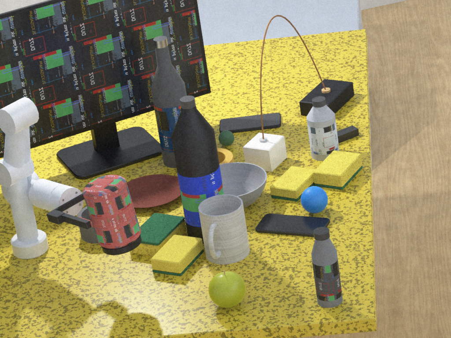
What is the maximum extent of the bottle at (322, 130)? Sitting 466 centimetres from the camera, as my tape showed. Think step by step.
Depth ≈ 466.0 cm (from the question)
Endpoints: (318, 96), (325, 158)
Apparent size = √((325 - 318)² + (158 - 96)²) = 62 px
Focal length ≈ 1790 px
Physical size = depth · apparent size / focal length = 466.0 · 62 / 1790 = 16.1 cm
